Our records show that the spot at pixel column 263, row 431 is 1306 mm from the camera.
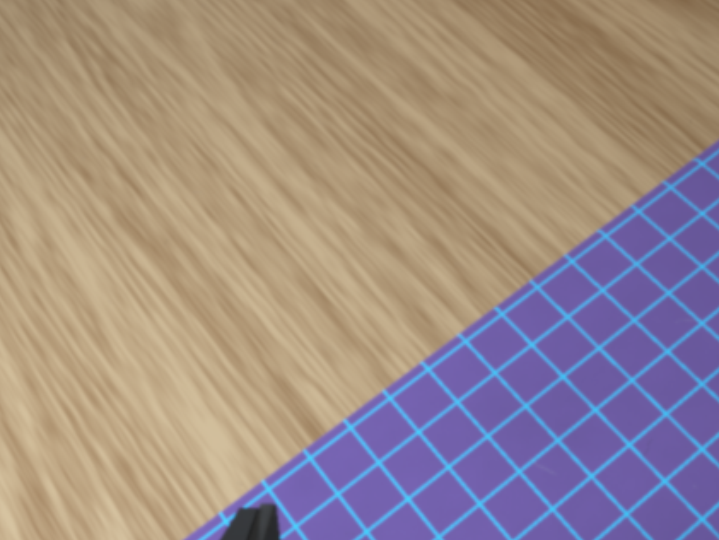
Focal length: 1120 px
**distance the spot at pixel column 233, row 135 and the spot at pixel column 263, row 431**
Around 452 mm

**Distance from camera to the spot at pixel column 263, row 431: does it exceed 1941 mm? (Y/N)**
N

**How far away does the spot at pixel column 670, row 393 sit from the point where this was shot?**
Around 480 mm

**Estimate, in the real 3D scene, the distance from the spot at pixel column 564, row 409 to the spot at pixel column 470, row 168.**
Around 989 mm

